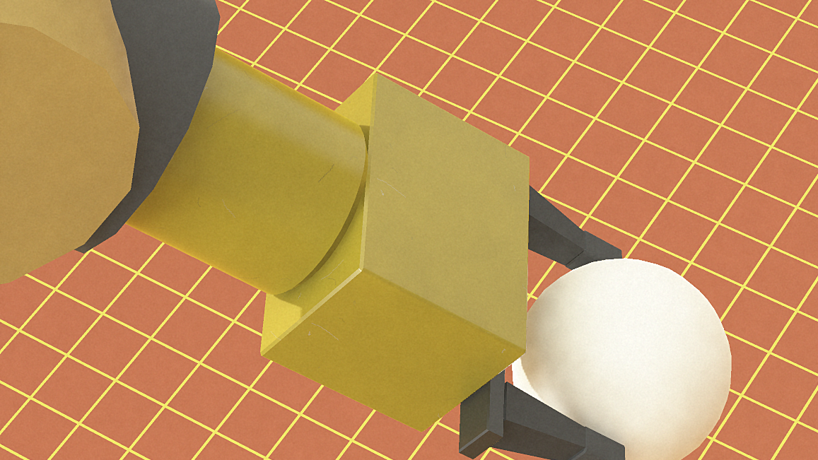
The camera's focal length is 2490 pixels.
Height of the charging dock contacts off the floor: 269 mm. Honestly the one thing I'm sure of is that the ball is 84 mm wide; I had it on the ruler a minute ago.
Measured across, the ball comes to 84 mm.
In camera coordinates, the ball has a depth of 935 mm.
